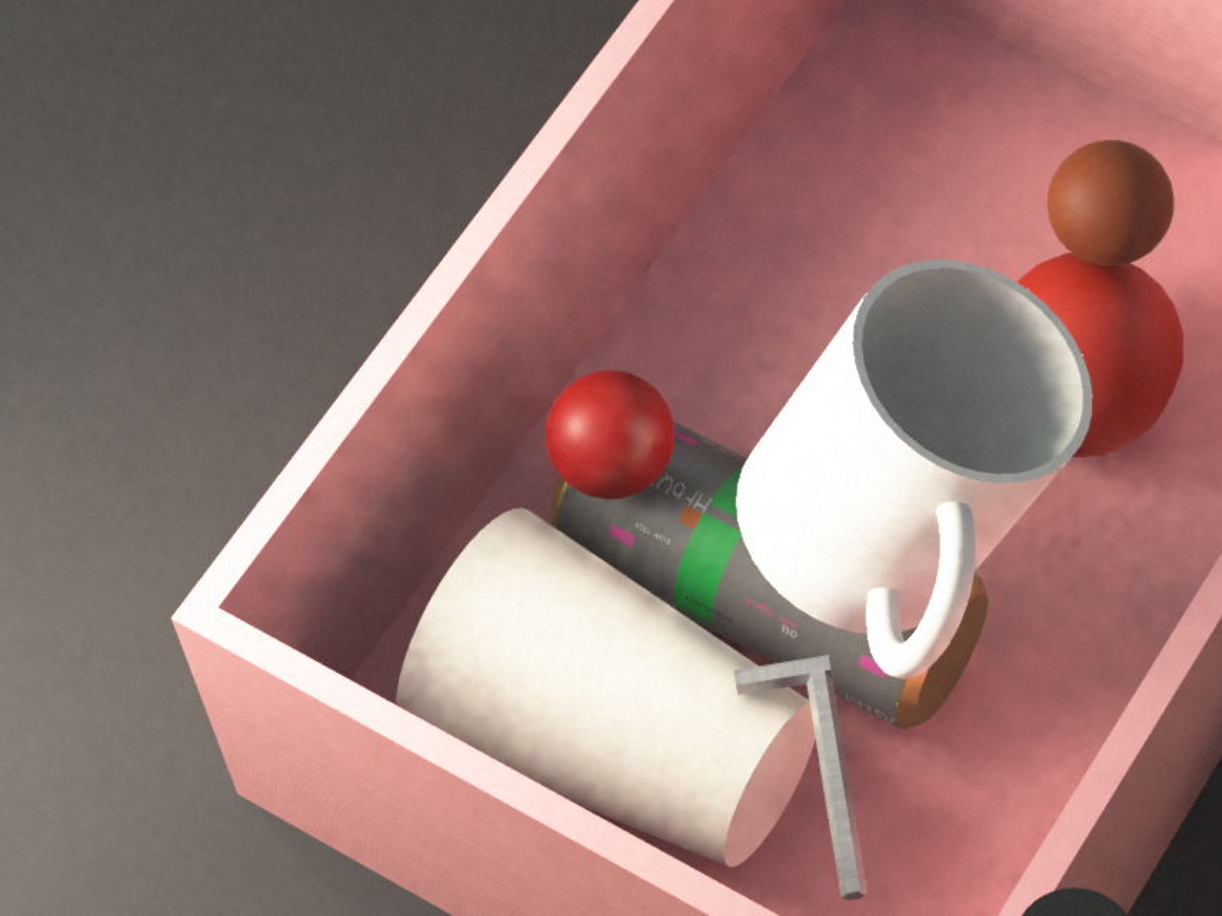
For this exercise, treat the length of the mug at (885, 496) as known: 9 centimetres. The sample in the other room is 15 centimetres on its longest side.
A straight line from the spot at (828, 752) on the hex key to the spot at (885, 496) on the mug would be 6 centimetres long.
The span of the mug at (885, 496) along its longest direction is 9 centimetres.
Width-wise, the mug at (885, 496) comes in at 6 centimetres.
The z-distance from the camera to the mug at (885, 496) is 85 centimetres.
